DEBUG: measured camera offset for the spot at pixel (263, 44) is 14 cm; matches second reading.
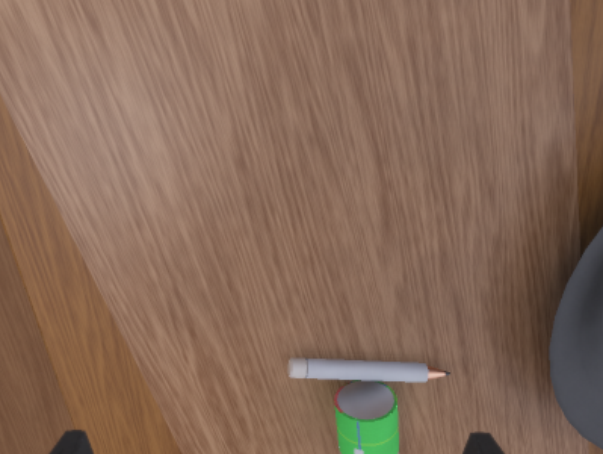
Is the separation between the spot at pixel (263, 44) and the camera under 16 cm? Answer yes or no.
Yes.
